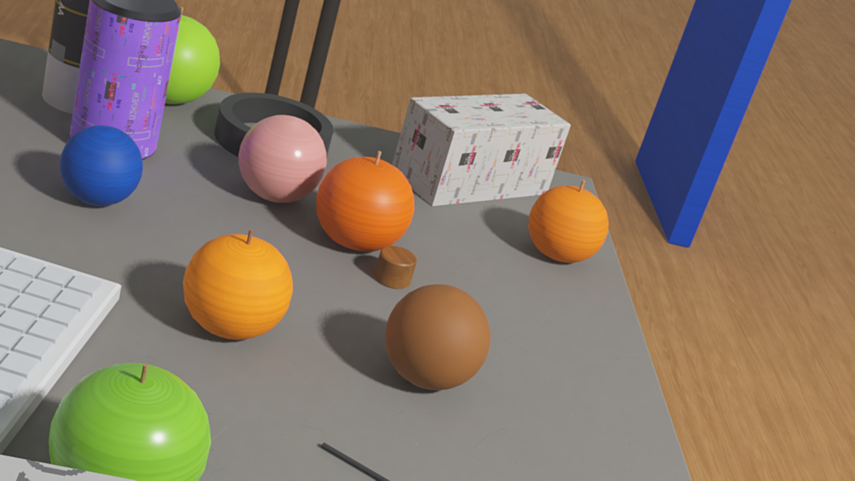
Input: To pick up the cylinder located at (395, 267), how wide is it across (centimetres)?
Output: roughly 2.6 cm
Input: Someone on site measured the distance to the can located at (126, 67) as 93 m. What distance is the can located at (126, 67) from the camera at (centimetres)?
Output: About 92.7 cm, going by the photo. Is 93 m a typo?
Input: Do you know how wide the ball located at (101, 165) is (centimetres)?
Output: roughly 5.5 cm
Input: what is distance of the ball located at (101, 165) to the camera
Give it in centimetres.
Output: roughly 86.8 cm
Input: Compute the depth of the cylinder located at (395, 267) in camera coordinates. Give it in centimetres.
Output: roughly 90.3 cm
